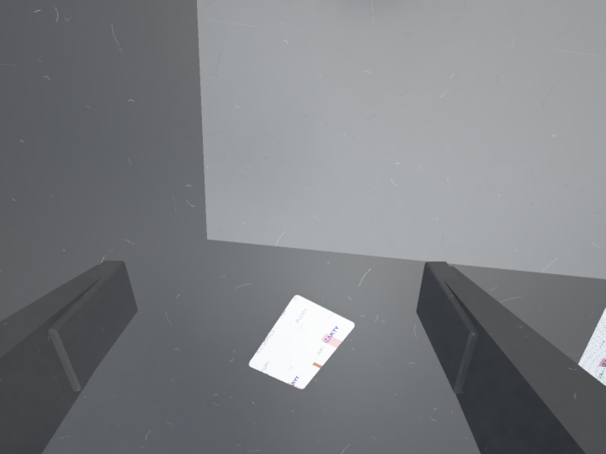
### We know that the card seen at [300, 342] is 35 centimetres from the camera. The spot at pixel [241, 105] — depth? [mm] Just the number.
256

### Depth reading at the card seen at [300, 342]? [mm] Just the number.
350

